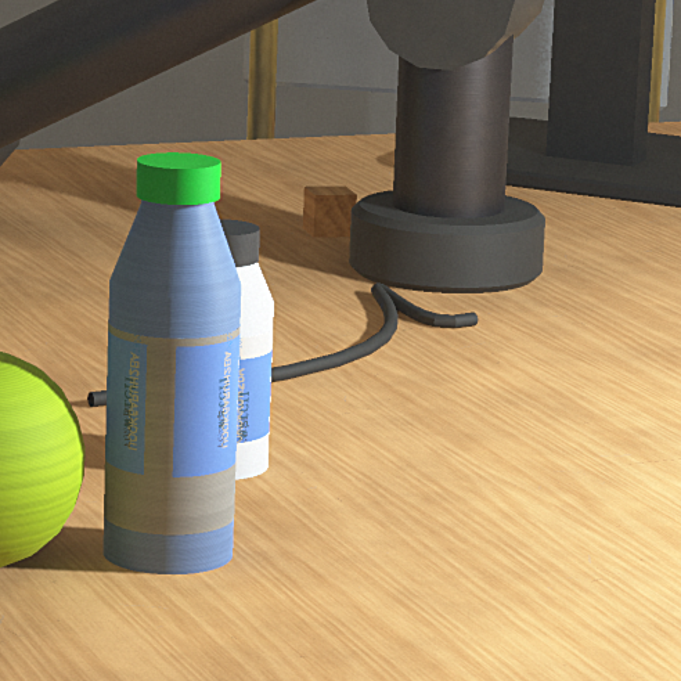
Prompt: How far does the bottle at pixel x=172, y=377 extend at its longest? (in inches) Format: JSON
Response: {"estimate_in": 6}

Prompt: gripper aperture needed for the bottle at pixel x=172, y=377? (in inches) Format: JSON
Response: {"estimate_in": 1.8}

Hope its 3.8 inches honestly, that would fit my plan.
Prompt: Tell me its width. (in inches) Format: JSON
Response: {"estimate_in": 1.8}

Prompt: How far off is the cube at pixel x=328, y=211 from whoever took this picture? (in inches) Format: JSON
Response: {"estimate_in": 65}

